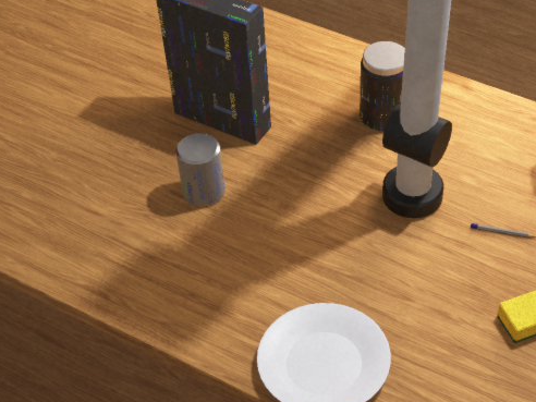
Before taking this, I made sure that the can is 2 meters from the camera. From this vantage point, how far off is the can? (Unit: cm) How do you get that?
Depth = 200.0 cm (given)
Answer: 200.0 cm
